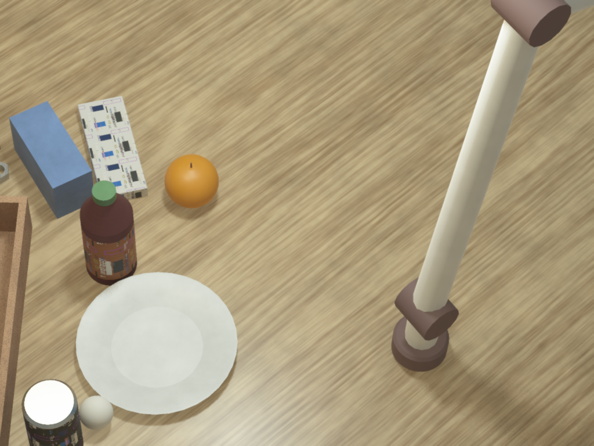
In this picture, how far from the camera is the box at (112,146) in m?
Looks like 2.5 meters.
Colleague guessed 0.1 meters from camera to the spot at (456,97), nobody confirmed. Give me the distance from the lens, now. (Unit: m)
2.6 meters.
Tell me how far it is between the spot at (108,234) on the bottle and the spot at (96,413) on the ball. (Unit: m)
Roughly 0.2 meters.
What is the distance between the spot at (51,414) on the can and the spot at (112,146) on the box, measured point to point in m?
Around 0.5 meters.
